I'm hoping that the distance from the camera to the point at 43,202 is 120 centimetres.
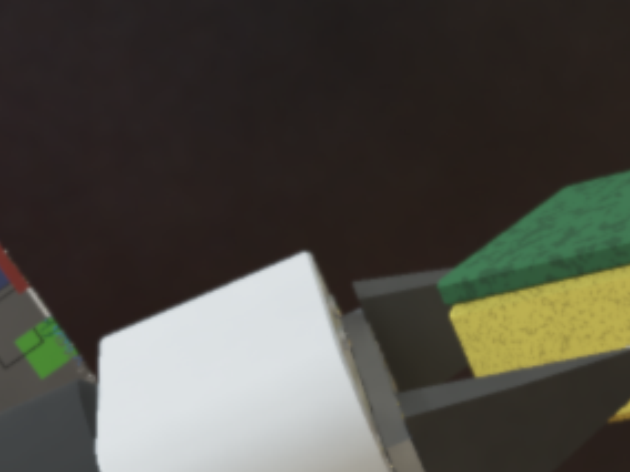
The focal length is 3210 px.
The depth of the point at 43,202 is 115.7 centimetres.
